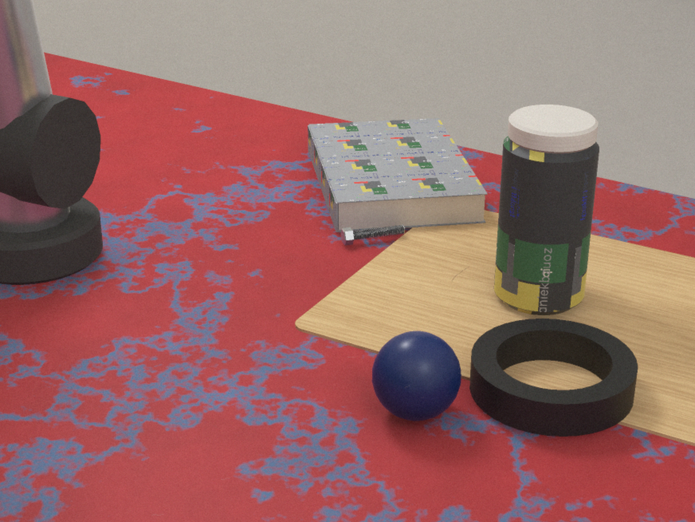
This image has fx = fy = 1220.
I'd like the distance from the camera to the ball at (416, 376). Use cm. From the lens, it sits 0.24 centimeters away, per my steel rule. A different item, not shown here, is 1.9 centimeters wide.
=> 0.24 centimeters can't be right. It looks like about 74.5 centimeters.
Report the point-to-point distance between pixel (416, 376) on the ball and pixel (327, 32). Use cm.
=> ~397.2 centimeters.
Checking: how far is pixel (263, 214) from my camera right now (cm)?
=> ~106.5 centimeters.
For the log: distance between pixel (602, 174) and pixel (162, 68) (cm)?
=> ~162.8 centimeters.
